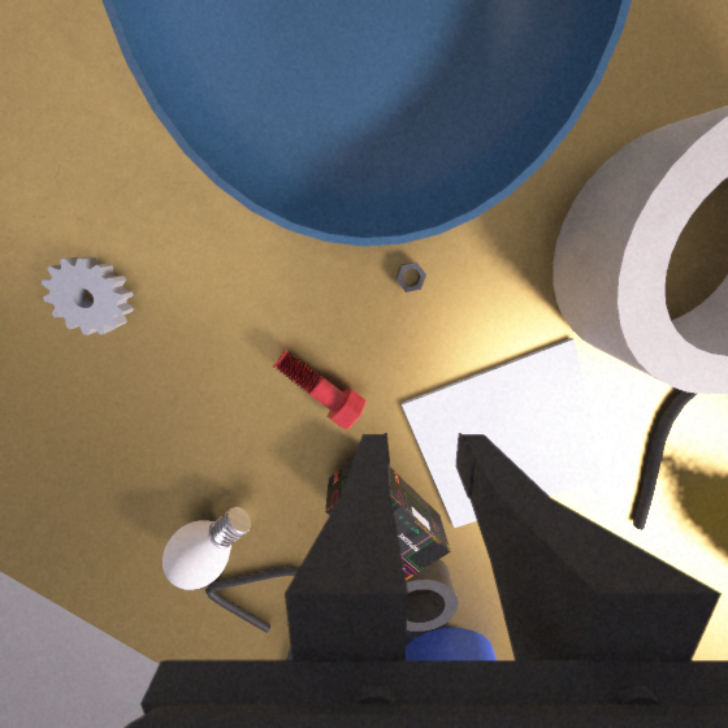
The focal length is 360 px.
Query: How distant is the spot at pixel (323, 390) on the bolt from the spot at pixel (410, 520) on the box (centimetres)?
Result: 8.7 centimetres.
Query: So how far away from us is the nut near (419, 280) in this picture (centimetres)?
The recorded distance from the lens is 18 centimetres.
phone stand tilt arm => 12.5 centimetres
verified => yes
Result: 18 centimetres.
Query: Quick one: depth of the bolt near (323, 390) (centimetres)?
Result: 19 centimetres.
